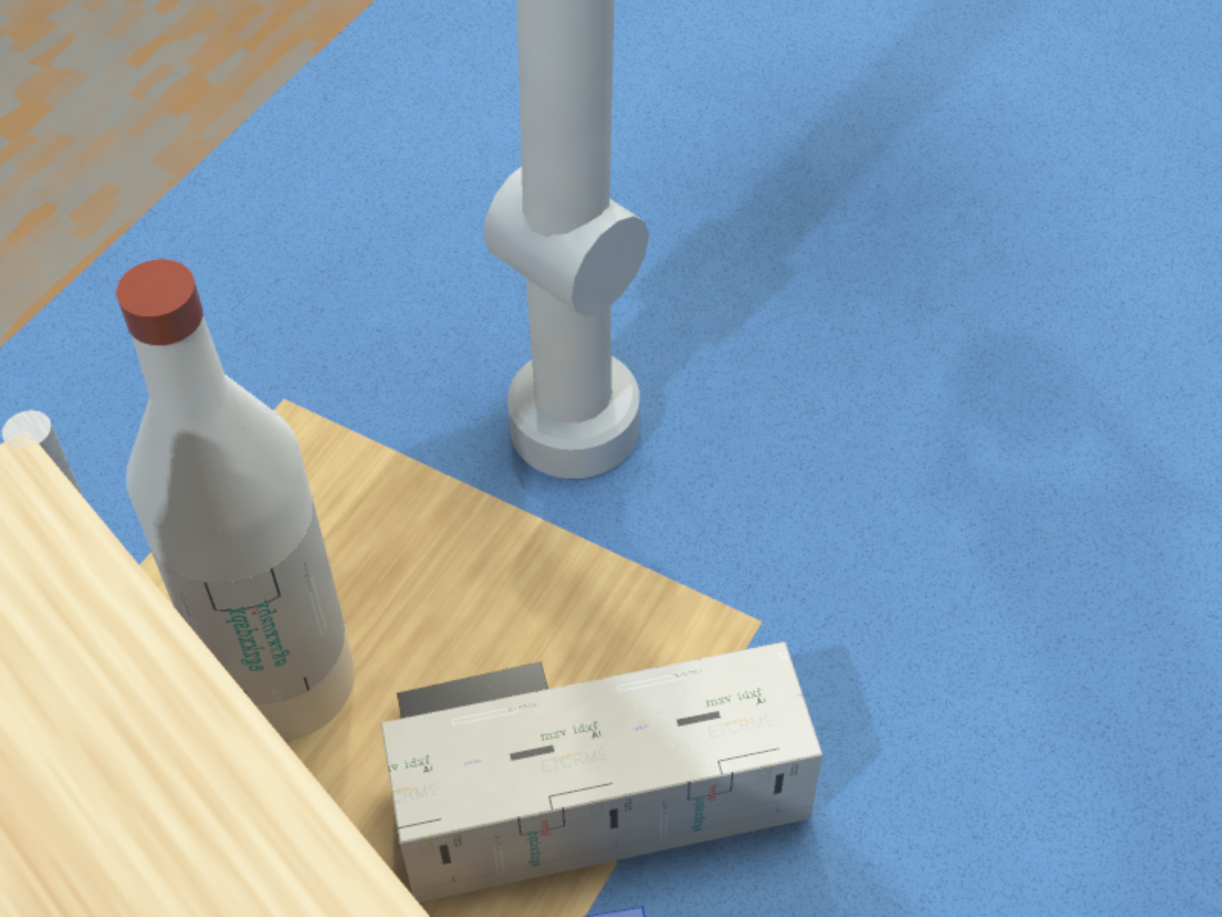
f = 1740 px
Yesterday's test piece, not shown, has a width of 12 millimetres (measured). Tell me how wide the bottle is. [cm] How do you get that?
Distance from the camera ≈ 75.4 cm
Endpoints: (144, 530), (303, 468)
Span in the image = √((303 − 144)² + (530 − 468)²) = 171 px
Physical span = distance from the camera × span in the image / focal length = 75.4 × 171 / 1740 = 7.4 cm
